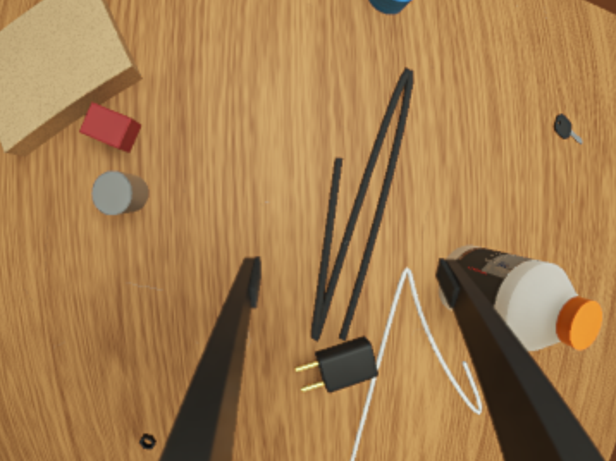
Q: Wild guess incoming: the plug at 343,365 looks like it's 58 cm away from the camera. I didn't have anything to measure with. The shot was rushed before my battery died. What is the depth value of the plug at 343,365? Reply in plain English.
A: The camera is separated from the plug at 343,365 by 29 cm.
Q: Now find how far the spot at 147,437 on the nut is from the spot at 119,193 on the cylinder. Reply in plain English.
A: Between the spot at 119,193 on the cylinder and the spot at 147,437 on the nut, the distance is 20.7 cm.
